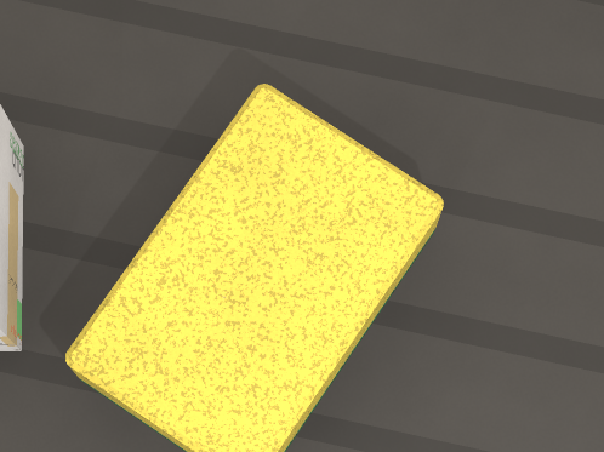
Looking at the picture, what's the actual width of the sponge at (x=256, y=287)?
0.07 m
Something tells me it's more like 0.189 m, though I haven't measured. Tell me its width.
0.07 m
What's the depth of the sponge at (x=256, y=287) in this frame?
0.507 m
